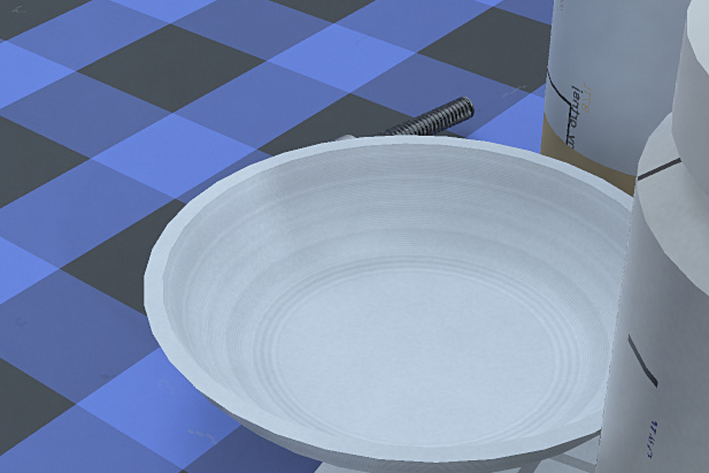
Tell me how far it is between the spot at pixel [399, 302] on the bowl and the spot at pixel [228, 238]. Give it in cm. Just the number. 3.1
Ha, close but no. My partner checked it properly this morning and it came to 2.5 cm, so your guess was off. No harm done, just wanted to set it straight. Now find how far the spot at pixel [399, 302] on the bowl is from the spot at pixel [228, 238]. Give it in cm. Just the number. 2.5
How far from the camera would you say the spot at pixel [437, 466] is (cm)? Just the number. 16.2
